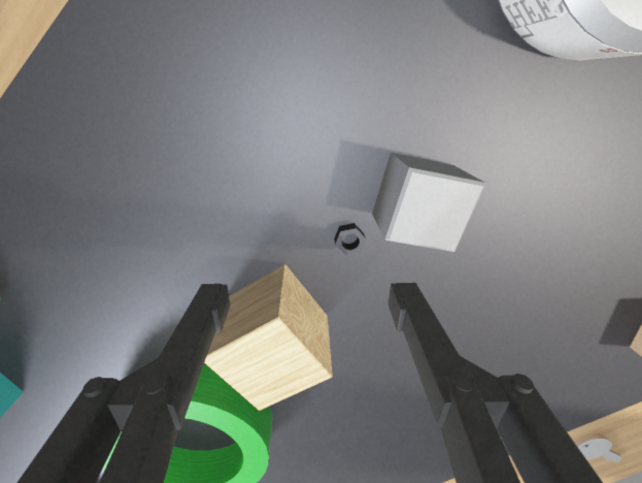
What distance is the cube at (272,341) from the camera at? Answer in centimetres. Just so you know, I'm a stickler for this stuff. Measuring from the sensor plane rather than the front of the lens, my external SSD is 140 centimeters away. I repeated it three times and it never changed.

12.5 centimeters

